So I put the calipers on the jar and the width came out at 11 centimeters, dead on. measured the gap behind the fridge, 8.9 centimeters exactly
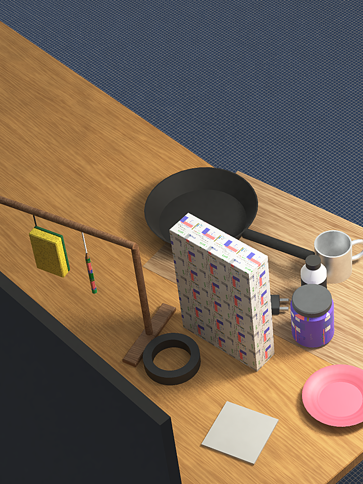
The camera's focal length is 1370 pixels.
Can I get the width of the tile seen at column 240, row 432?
15 centimeters.

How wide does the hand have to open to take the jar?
11 centimeters.

